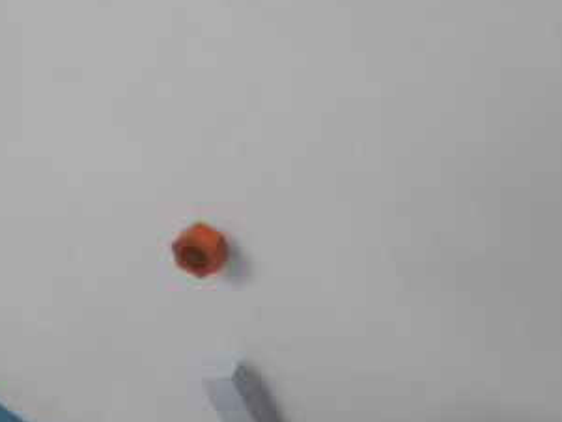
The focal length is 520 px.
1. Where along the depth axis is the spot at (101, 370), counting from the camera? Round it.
Its depth is about 20 centimeters.
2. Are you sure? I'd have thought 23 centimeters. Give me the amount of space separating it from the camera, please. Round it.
About 20 centimeters from the camera.
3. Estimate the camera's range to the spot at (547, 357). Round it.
About 13 centimeters.
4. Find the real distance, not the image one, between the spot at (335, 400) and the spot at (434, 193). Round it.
Looks like 8 centimeters.
